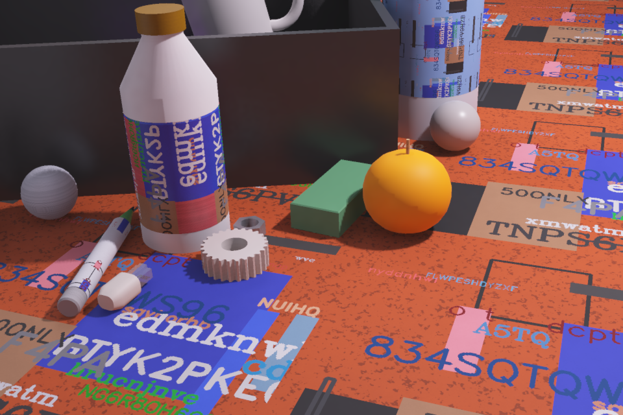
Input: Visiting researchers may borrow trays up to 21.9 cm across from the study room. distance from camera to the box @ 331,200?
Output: 52.7 cm
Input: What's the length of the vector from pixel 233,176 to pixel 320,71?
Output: 10.8 cm
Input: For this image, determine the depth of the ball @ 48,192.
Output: 53.7 cm
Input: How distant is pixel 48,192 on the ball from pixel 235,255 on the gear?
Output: 15.7 cm
